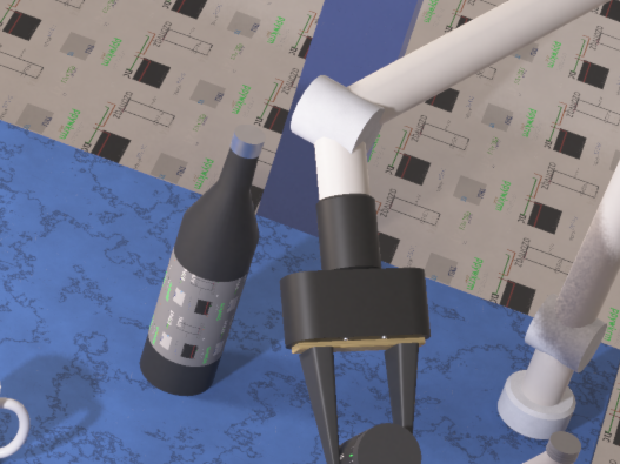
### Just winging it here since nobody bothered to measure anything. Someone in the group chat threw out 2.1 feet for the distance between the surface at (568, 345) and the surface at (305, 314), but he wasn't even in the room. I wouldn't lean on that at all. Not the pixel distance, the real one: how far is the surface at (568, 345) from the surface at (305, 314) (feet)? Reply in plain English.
~1.7 feet

